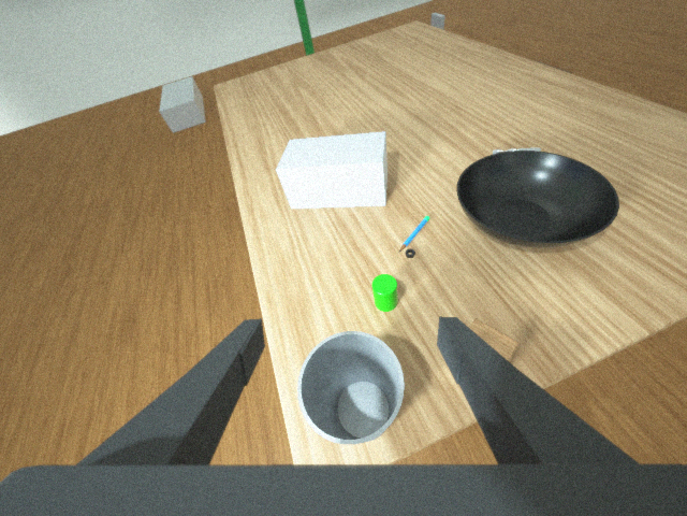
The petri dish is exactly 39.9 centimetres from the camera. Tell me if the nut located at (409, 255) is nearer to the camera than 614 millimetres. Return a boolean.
True

